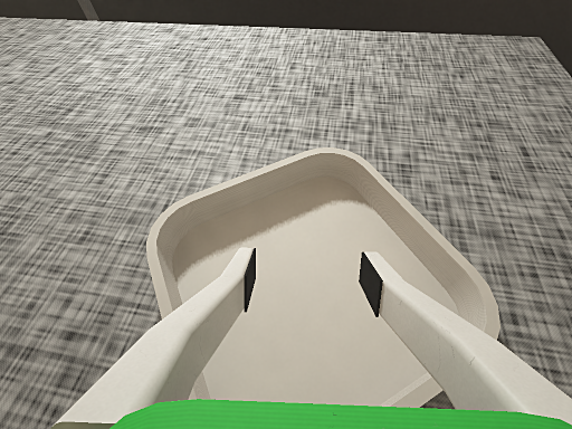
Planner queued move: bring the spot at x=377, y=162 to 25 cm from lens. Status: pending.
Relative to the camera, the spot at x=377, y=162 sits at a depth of 30 cm.
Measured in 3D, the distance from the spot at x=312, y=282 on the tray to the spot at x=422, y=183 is 16 cm.
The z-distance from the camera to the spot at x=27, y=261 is 24 cm.
